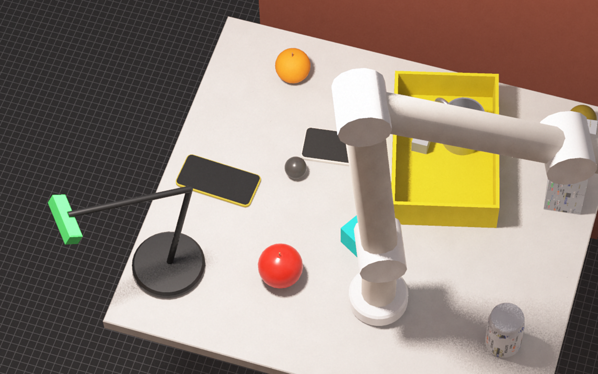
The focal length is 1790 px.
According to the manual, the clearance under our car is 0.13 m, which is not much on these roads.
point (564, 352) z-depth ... 4.18 m
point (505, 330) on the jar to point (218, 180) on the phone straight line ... 0.64 m
